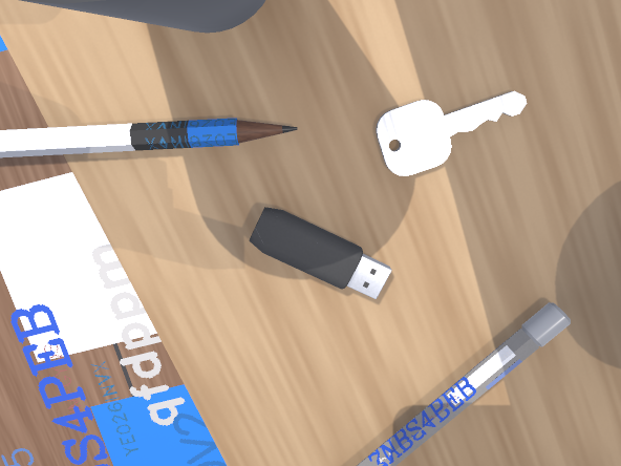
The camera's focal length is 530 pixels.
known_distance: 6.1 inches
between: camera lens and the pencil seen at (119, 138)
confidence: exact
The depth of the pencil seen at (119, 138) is 6.1 inches.
